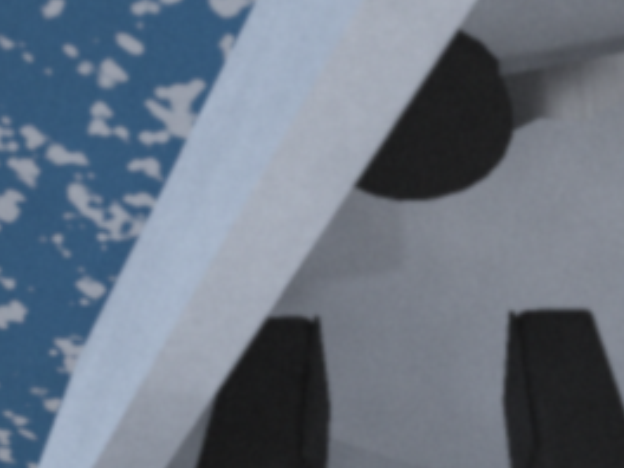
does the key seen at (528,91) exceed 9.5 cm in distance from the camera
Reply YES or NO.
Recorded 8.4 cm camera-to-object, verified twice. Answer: NO
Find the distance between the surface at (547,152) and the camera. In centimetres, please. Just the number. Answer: 9.2
